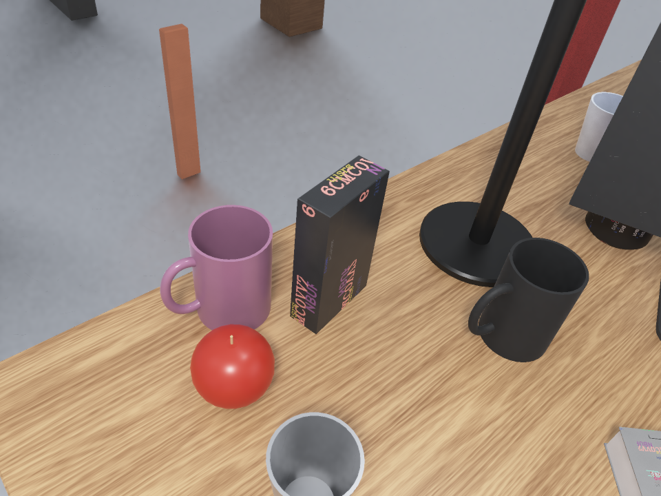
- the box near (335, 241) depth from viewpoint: 518 millimeters
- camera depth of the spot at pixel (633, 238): 726 millimeters
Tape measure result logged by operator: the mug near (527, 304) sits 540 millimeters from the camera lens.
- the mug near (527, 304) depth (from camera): 540 millimeters
